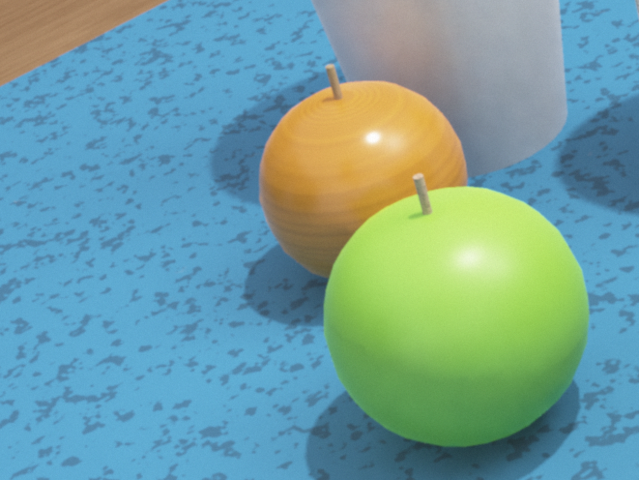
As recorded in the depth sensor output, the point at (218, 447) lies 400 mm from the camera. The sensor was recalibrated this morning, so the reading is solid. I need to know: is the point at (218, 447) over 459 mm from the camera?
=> No
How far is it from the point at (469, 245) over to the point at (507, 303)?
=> 13 mm
